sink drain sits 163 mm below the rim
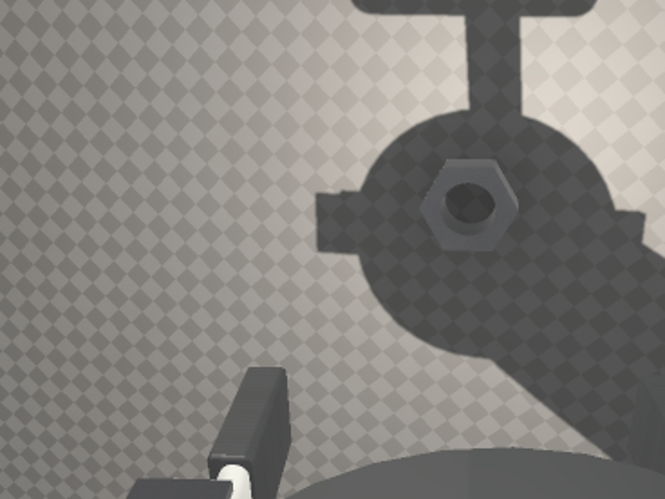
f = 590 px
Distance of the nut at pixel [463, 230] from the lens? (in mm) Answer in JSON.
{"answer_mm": 223}
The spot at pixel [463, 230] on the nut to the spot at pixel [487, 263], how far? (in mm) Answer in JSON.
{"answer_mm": 22}
